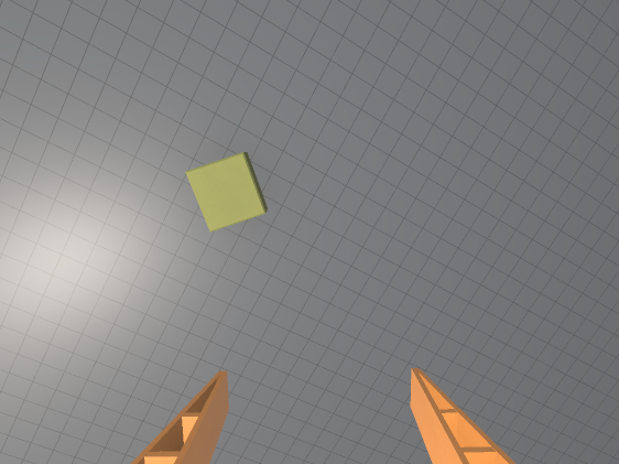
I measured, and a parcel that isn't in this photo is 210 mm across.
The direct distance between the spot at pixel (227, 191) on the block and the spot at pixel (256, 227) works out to 33 mm.
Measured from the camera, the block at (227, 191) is 178 mm away.
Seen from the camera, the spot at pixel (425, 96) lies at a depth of 192 mm.
